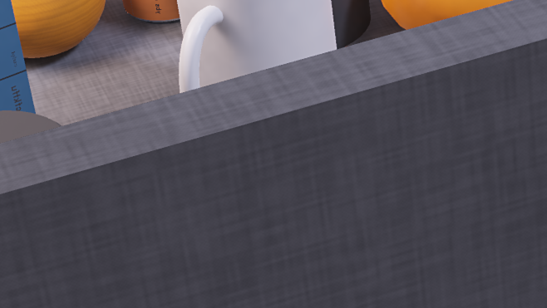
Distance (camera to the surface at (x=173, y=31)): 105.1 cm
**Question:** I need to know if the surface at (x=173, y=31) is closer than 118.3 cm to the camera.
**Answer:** Yes.

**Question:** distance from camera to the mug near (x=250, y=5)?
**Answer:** The camera is 90 cm from the mug near (x=250, y=5).

